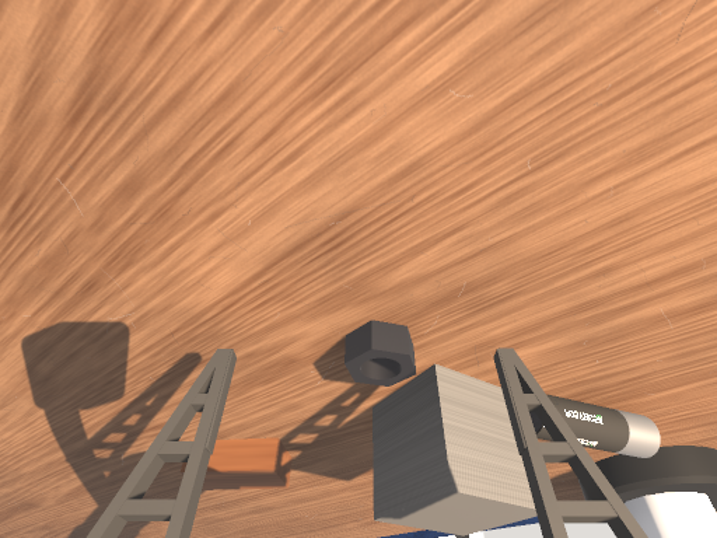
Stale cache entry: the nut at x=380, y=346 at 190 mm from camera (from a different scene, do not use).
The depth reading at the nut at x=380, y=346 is 151 mm.
